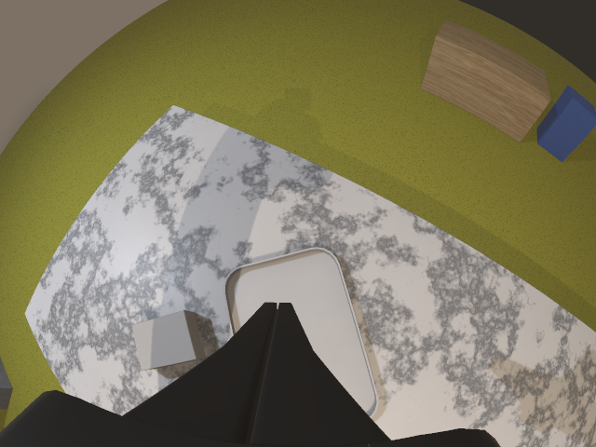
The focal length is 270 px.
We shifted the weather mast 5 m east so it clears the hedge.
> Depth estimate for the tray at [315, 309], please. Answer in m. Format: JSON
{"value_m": 0.359}
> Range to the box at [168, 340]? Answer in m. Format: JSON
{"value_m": 0.322}
